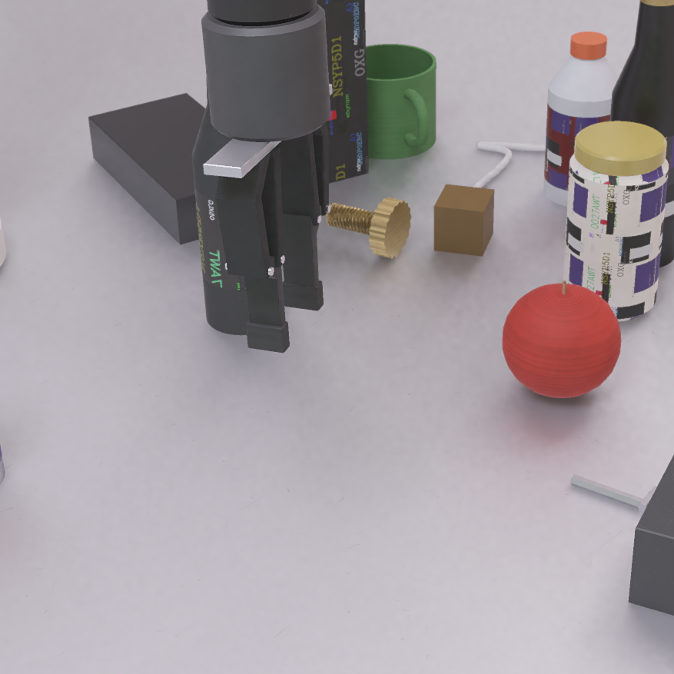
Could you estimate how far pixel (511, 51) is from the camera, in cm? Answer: 163 centimetres
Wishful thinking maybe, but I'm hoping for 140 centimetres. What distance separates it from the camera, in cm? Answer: 163 centimetres
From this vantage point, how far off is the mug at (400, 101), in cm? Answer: 139 centimetres
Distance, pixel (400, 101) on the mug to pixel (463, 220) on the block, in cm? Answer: 18.9 centimetres
